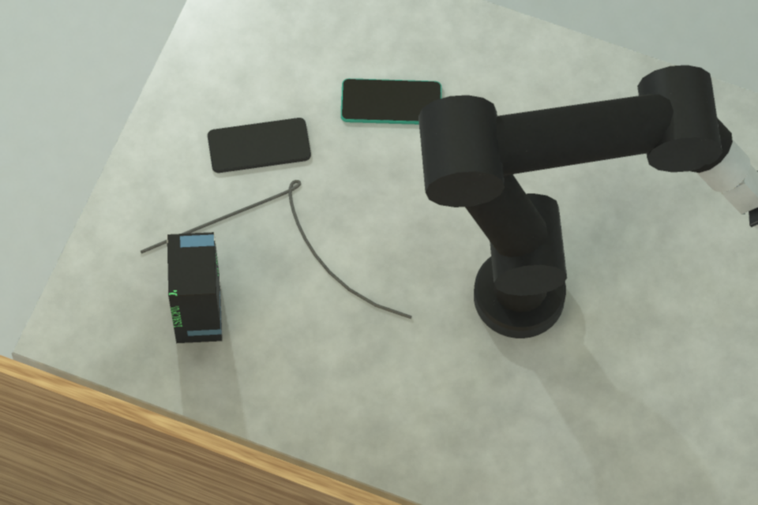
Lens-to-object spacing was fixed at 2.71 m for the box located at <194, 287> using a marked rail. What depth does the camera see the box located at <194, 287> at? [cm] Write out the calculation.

Depth = 271.0 cm, as given
So the depth is 271.0 cm.
